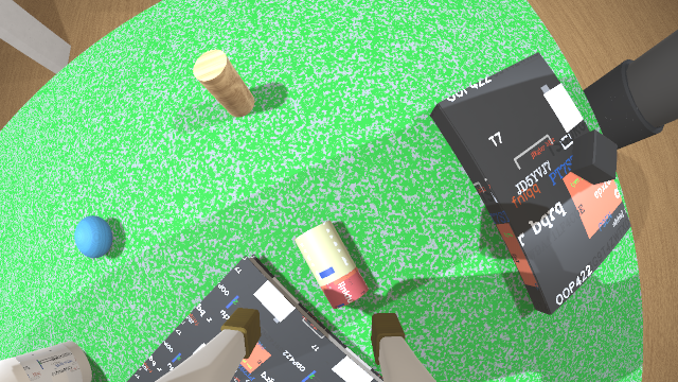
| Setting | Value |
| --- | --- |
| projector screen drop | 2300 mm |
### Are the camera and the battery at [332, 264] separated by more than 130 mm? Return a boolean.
True

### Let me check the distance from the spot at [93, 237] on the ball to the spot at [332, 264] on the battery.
It comes to 187 mm.

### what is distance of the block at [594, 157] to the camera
149 mm.

